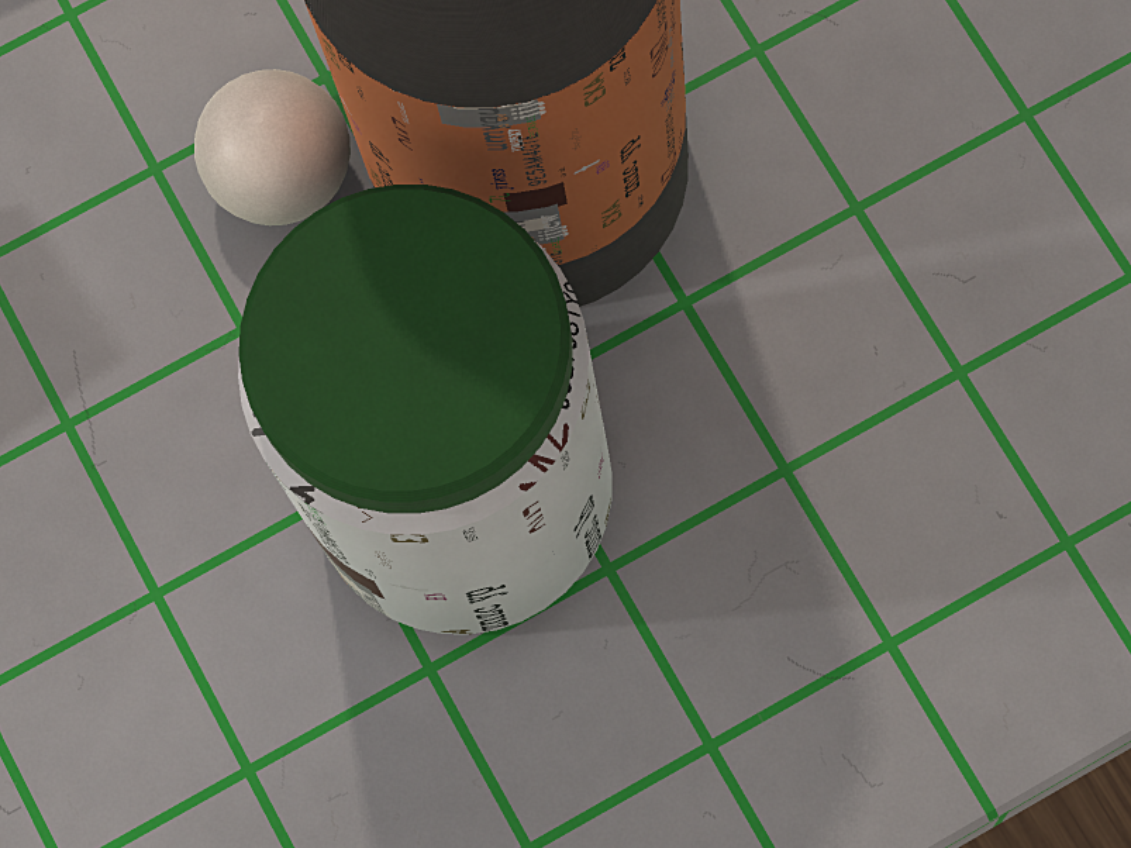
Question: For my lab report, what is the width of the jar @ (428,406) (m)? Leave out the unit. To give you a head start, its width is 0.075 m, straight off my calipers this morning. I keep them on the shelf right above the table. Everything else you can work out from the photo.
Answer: 0.075

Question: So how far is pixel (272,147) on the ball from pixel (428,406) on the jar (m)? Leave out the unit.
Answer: 0.146

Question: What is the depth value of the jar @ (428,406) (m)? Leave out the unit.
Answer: 0.599

